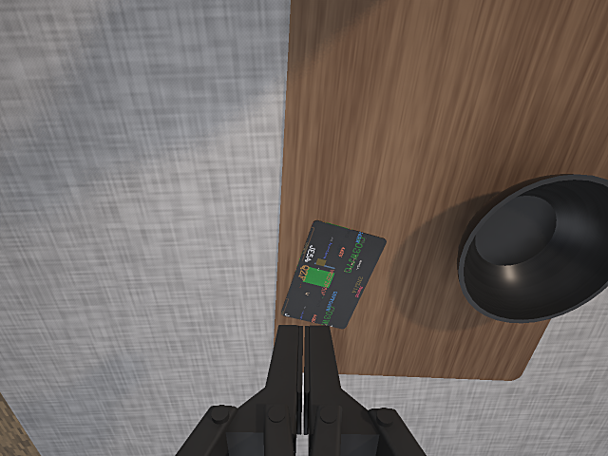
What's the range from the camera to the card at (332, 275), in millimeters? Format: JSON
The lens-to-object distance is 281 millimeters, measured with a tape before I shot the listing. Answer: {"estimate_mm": 281}
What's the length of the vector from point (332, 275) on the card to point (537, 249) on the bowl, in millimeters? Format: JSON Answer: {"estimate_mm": 163}
